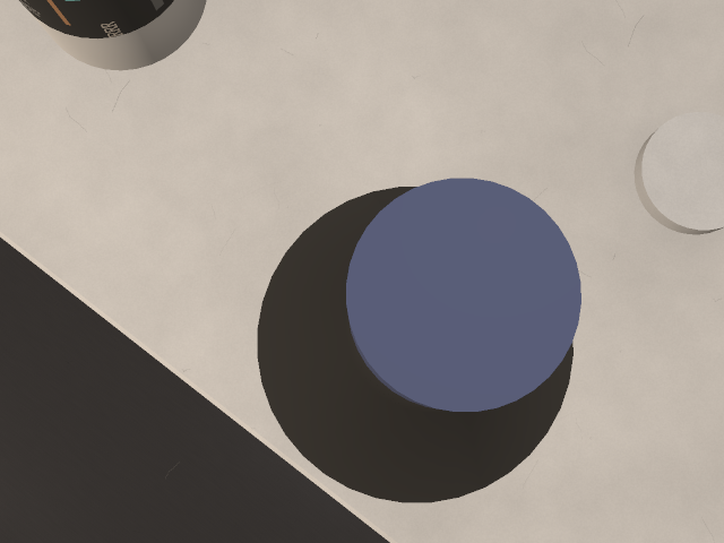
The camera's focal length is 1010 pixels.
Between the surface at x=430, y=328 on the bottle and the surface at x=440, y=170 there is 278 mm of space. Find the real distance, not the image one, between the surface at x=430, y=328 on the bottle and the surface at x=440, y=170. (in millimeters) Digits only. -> 278
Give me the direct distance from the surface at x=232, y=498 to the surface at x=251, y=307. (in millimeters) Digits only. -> 616
